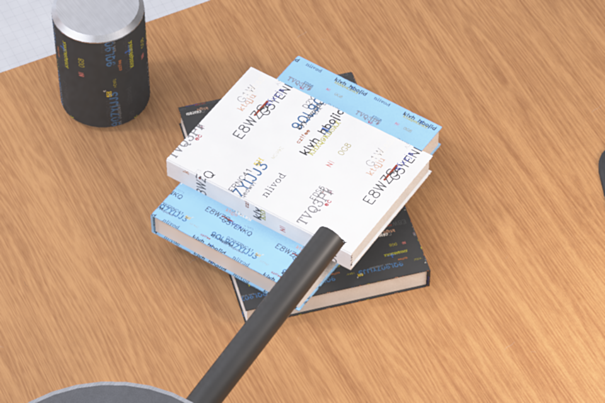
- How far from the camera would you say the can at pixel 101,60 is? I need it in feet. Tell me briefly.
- I'd estimate 6.7 ft.
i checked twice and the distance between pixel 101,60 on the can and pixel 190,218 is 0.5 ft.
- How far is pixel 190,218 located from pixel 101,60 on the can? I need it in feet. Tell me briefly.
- It's 0.5 ft.
